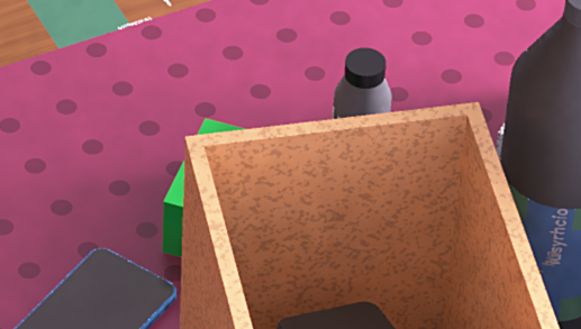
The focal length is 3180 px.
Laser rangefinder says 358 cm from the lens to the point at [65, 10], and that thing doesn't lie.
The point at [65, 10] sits 358 cm from the camera.
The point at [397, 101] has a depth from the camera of 254 cm.
